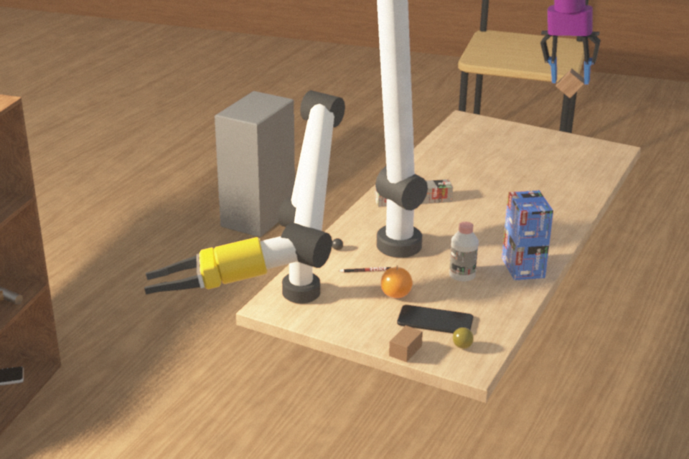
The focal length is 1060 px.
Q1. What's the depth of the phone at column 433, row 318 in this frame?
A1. 2.07m

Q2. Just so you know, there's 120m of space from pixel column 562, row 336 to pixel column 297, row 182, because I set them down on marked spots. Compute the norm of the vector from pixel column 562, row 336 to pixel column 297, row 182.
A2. I think there's been a mix-up: it looks like 1.43m, not 120m.

